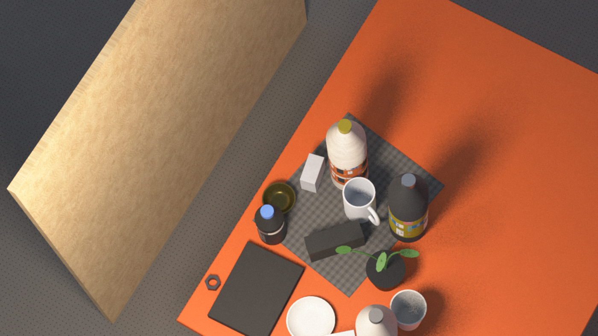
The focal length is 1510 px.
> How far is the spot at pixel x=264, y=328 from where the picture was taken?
11.1 feet.
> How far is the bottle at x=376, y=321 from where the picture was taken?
10.1 feet.
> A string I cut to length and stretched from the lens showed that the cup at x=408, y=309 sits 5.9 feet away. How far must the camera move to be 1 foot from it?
4.9 feet.
